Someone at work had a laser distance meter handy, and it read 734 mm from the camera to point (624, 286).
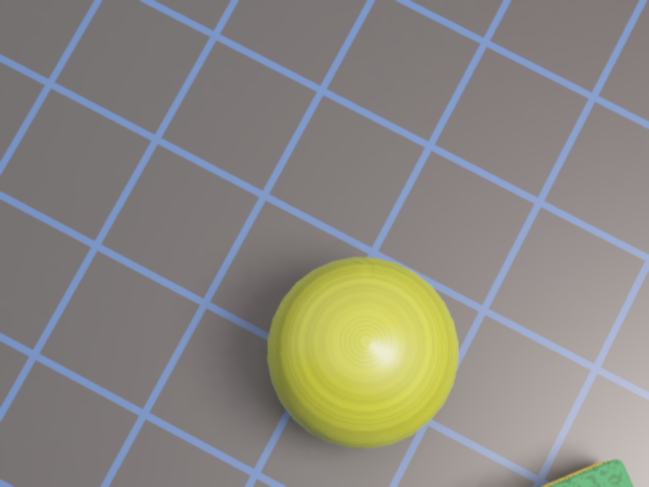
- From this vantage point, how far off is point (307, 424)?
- 667 mm
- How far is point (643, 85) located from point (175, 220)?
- 237 mm
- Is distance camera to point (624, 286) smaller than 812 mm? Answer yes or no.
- yes
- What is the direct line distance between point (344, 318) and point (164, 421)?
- 123 mm
